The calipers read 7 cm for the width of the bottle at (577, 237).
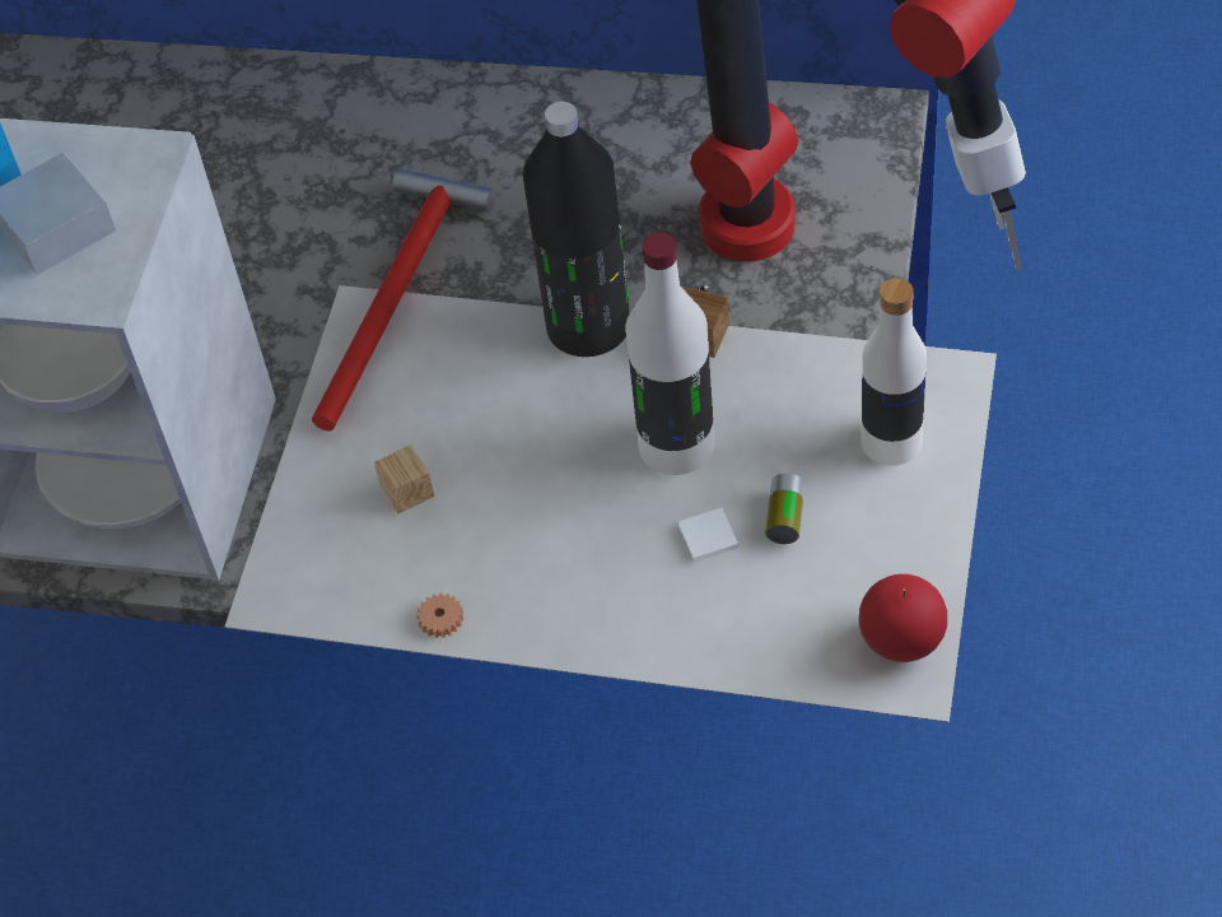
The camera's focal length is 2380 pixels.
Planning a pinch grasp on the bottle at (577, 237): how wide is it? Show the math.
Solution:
Actual size = 7.0 cm (from the question)
Answer: 7.0 cm
